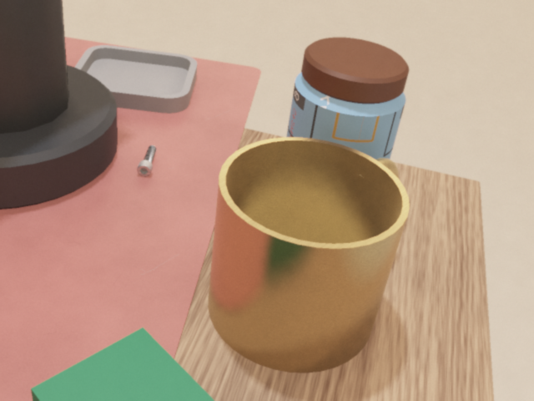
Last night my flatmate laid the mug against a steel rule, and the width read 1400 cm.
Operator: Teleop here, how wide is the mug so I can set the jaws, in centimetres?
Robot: It looks closer to 8.1 cm, so I'd double-check that 1400 cm.
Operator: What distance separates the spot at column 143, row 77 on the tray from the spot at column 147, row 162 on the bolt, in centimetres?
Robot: 13.7 cm.
